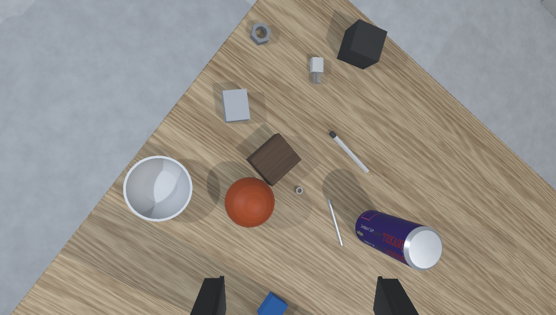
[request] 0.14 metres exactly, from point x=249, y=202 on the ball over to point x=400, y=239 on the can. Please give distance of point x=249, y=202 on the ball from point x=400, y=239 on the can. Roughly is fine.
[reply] 0.14 metres
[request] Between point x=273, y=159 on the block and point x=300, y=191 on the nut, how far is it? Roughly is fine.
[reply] 0.05 metres
